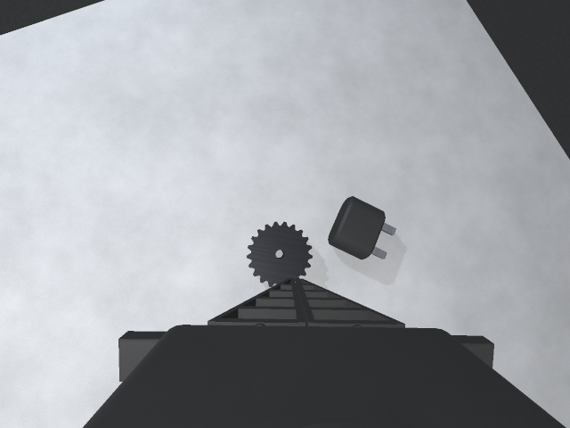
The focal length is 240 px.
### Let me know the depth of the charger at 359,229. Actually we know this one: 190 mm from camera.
Using the given value, 190 mm.

